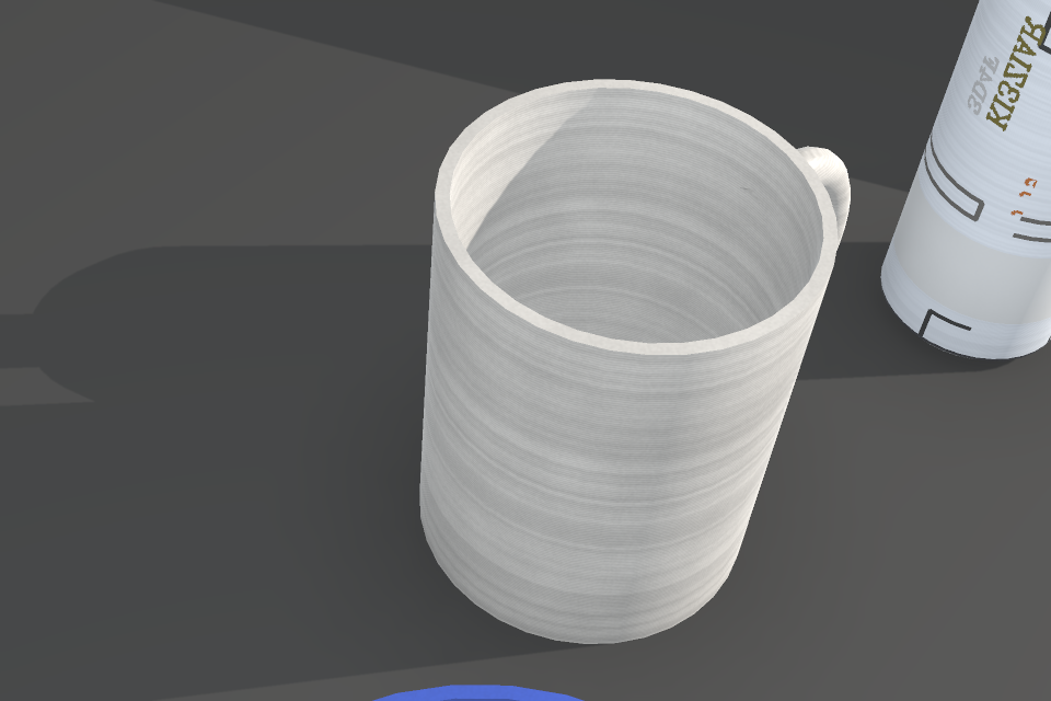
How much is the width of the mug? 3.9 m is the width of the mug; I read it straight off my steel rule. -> Roughly 0.079 m. The 3.9 m figure must have the wrong number or unit.
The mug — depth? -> 0.293 m
